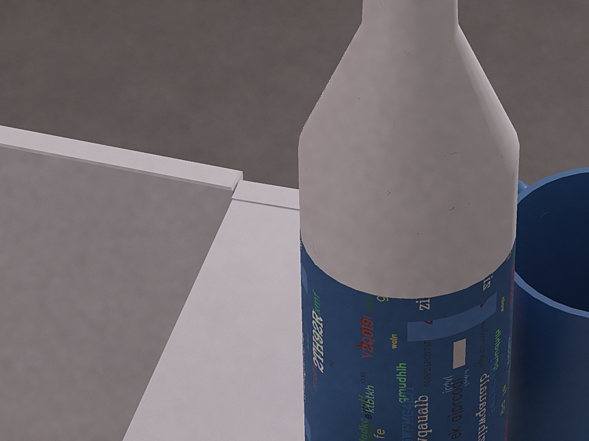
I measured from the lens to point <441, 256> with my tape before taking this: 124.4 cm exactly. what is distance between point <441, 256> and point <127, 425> approximately 58.2 cm
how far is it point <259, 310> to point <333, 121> approximately 32.9 cm
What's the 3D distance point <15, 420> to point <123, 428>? approximately 7.7 cm
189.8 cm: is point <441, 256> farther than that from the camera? no
